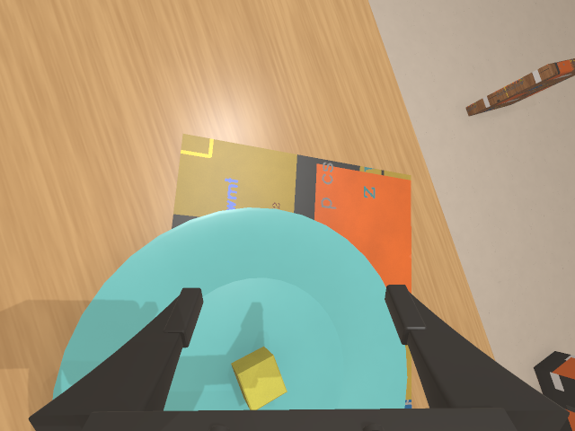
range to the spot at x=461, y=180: 148 centimeters.
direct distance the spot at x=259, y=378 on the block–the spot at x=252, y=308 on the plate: 5 centimeters.
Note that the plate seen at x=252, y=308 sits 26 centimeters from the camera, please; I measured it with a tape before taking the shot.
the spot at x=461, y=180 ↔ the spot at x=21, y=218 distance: 161 centimeters.
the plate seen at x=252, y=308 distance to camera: 26 centimeters.
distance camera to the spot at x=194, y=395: 24 centimeters.
